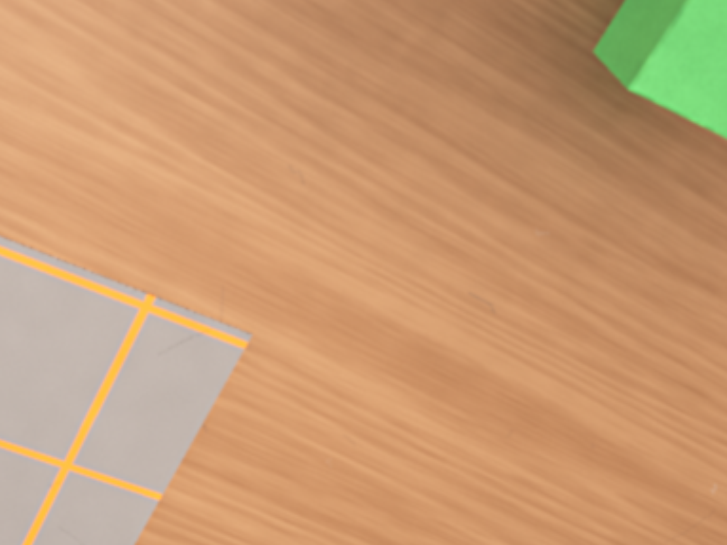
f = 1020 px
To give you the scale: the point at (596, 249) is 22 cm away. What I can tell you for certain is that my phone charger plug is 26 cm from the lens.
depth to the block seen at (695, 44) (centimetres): 18
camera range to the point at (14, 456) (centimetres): 23
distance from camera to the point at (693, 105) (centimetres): 18
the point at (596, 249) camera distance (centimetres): 22
